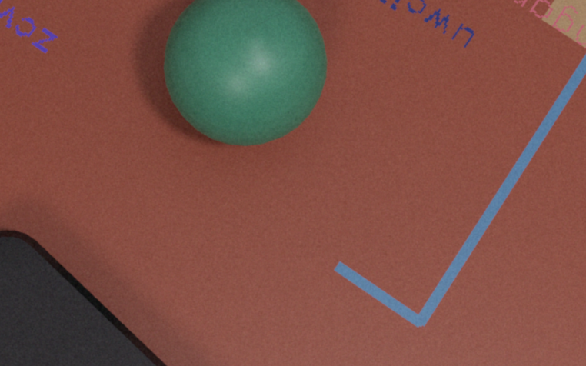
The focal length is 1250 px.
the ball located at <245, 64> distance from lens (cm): 28.5
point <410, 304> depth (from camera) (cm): 31.6
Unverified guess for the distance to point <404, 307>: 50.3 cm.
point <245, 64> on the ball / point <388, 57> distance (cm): 5.9
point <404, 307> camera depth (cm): 31.6
